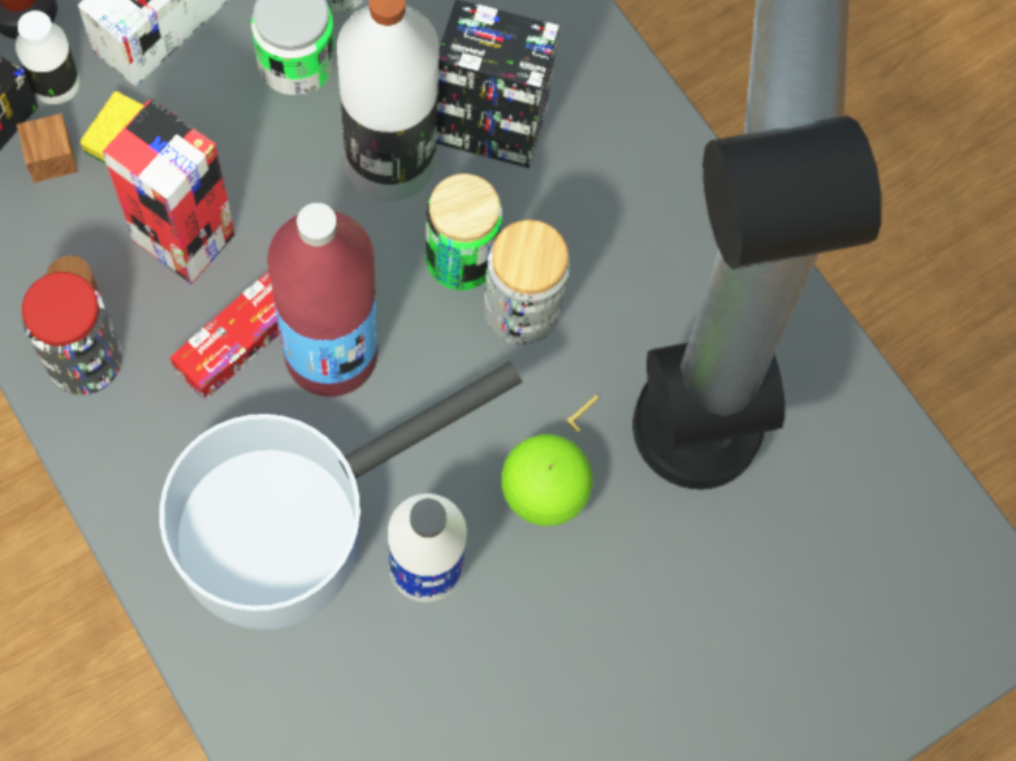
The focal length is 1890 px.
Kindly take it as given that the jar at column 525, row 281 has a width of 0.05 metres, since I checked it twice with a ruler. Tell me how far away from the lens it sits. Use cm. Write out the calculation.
Actual size: about 5.0 cm (your figure)
Endpoints: (487, 274), (564, 289)
Size in pixels = sqrt((564 - 487)^2 + (289 - 274)^2) = 78 px
Distance = focal length * actual size / size in pixels = 1890 * 5.0 / 78 = 121.2 cm
